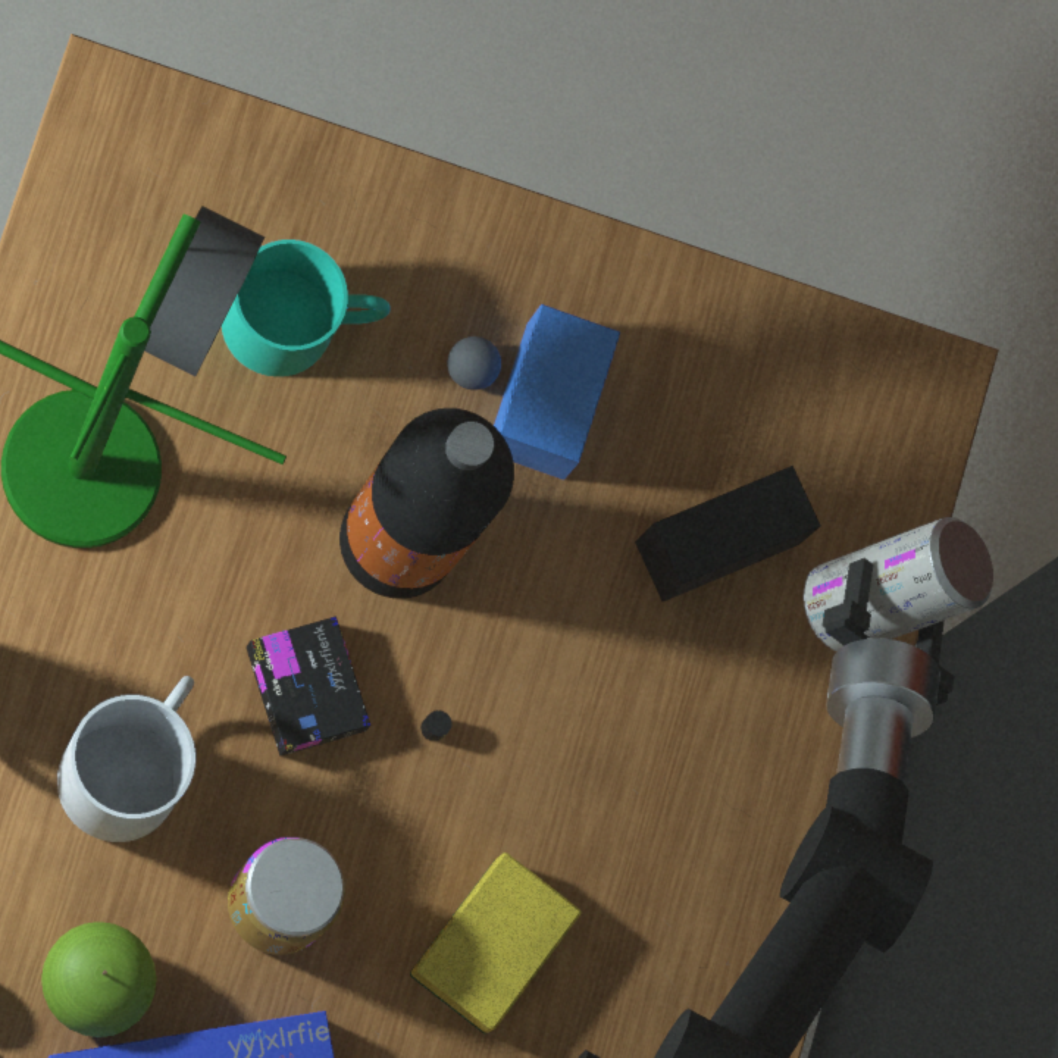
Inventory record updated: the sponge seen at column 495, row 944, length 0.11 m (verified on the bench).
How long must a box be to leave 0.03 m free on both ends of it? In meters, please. 0.17 m
